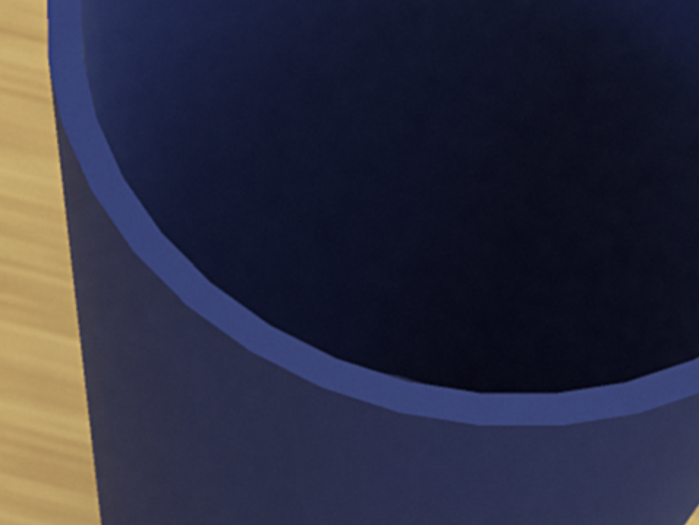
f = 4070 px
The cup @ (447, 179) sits 43.5 centimetres from the camera.
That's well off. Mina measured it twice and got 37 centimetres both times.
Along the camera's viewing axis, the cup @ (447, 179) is 37 centimetres out.
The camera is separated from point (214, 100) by 35 centimetres.
